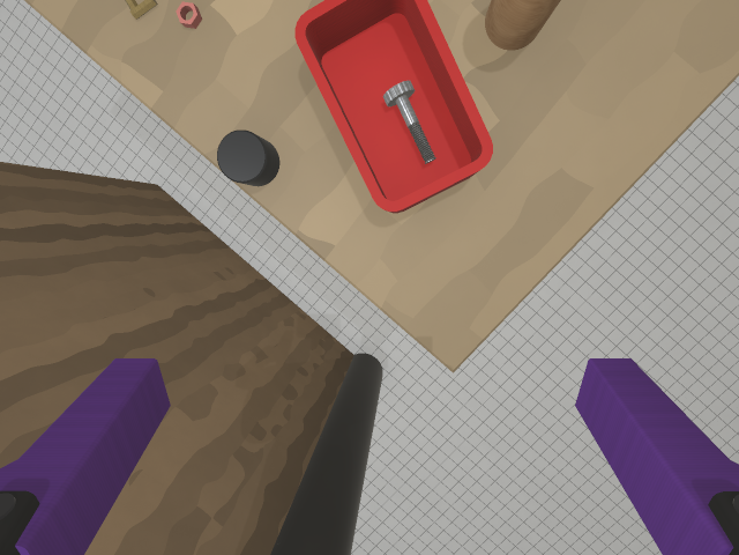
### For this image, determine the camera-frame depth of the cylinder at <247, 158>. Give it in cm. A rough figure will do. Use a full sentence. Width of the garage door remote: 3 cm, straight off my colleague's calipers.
The cylinder at <247, 158> is at a depth of 26 cm.

